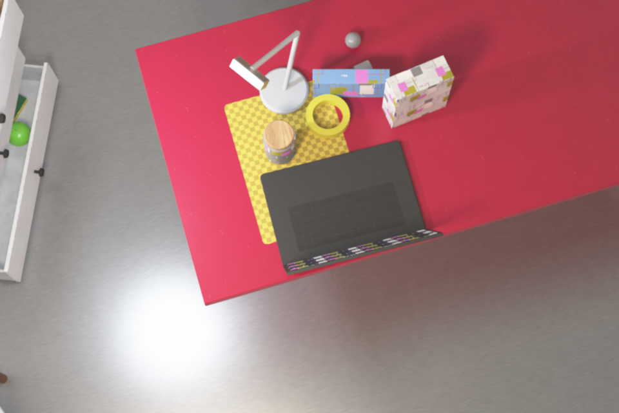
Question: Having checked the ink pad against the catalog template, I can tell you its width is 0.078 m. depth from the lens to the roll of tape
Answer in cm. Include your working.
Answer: Actual size ≈ 10.5 cm
Edge pixels: (306, 116), (349, 116)
Size in pixels = 349 − 306 = 43 px
Focal length ≈ 1100 px
Distance = focal length × actual size / size in pixels = 1100 × 10.5 / 43 = 268.6 cm
